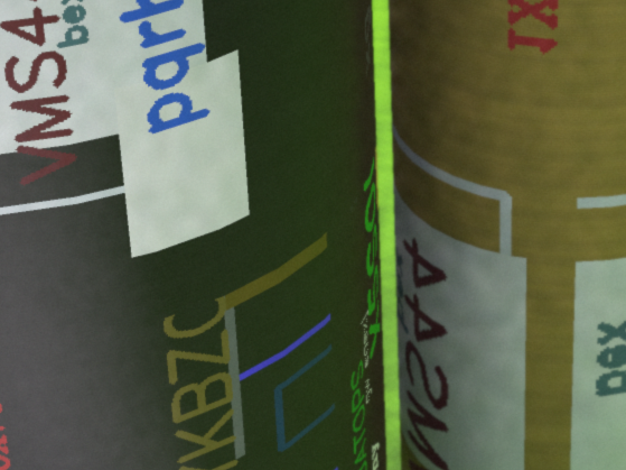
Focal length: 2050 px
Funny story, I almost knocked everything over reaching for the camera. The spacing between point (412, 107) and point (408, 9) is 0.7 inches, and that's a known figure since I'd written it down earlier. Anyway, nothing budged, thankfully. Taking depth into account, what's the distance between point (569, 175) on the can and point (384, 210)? approx. 7.7 inches
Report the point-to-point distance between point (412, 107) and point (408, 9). 0.7 inches
